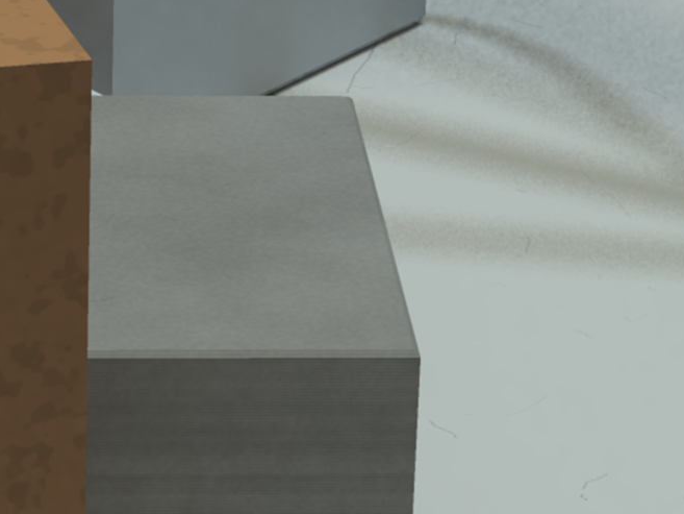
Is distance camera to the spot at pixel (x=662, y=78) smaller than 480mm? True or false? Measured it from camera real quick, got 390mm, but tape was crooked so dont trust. false
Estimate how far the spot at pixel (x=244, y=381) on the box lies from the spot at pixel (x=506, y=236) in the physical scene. 215mm
